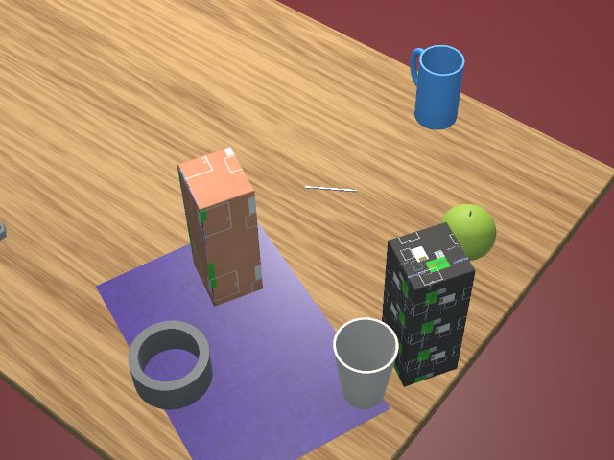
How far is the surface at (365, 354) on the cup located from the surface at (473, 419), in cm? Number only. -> 86.7
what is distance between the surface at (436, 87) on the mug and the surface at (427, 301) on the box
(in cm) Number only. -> 45.2
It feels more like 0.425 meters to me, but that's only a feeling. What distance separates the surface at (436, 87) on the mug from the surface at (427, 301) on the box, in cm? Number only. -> 45.2
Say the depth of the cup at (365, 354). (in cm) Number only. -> 128.4
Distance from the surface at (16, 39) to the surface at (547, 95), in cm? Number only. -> 143.1
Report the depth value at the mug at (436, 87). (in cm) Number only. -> 150.7
